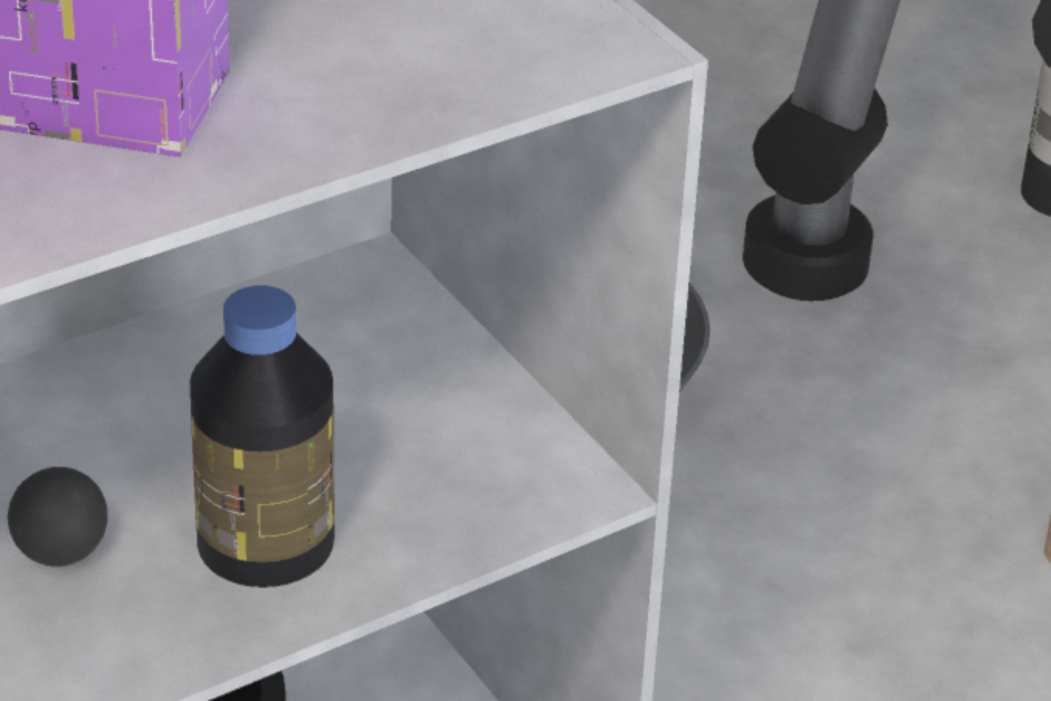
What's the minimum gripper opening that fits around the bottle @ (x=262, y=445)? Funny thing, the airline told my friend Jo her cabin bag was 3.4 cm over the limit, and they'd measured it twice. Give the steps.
Distance from the camera ≈ 112.0 cm
Opposite edges: (192, 438), (332, 434)
Apparent size = √((332 - 192)² + (438 - 434)²) = 140 px
Focal length ≈ 2670 px
True size = distance from the camera · apparent size / focal length = 112.0 · 140 / 2670 = 5.9 cm
